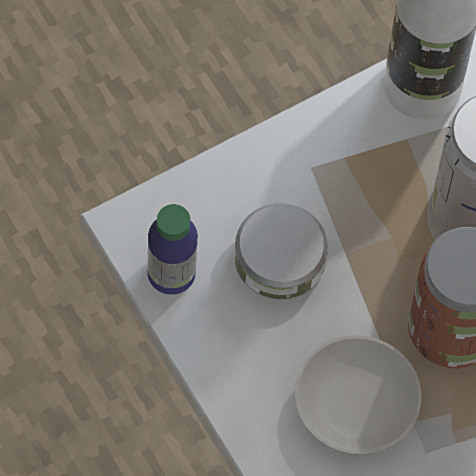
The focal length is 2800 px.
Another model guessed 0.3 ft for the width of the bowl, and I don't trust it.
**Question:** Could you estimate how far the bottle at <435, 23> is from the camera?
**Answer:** 8.2 ft, roughly.

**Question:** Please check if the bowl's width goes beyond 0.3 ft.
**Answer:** yes

